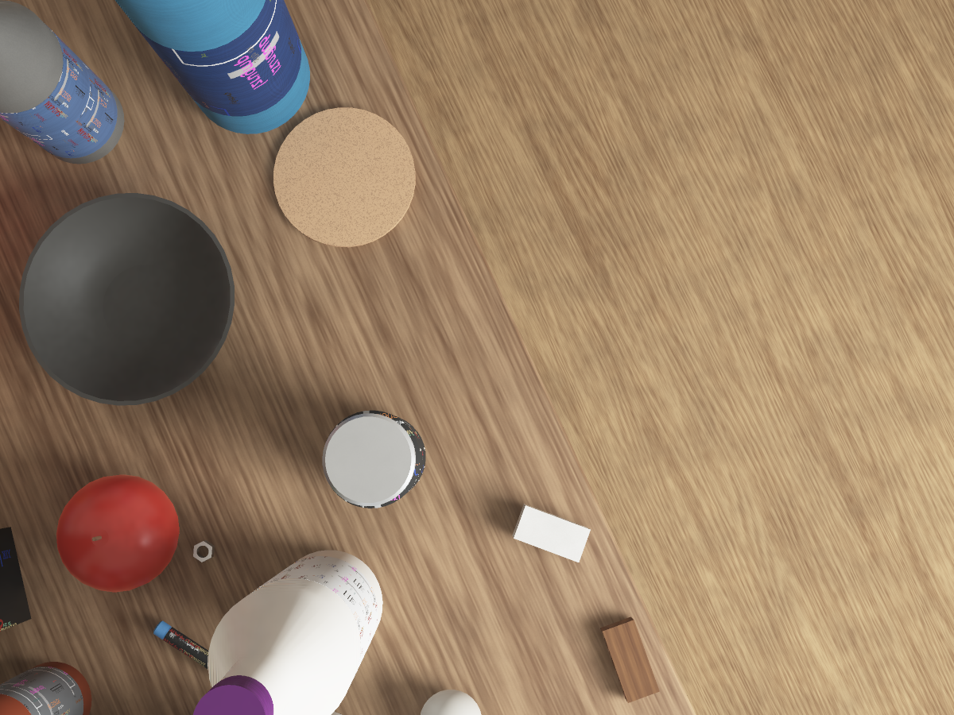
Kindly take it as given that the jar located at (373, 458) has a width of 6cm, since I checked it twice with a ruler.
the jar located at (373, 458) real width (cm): 6
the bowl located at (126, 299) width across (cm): 14
